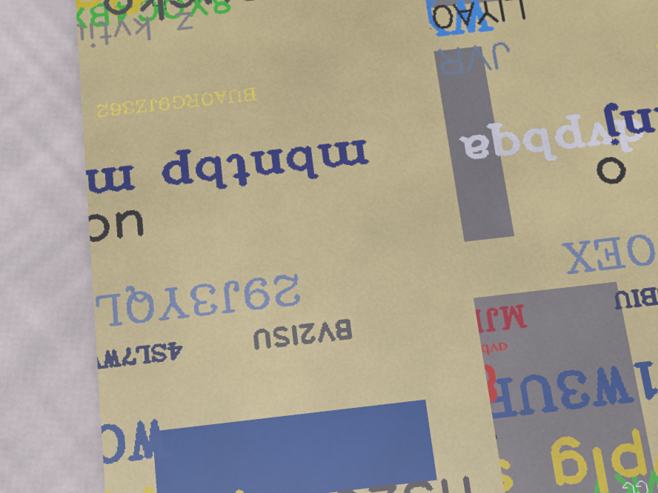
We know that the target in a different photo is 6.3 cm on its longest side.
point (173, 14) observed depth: 48.5 cm
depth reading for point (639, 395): 43.4 cm
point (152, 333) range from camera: 44.5 cm
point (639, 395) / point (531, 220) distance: 5.3 cm
